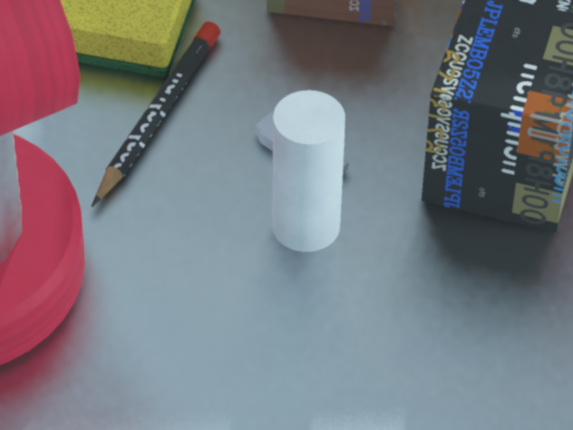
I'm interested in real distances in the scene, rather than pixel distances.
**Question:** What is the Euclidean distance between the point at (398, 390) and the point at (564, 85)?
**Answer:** Roughly 0.159 m

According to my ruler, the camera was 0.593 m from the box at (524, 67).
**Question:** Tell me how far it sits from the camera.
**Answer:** 0.593 m

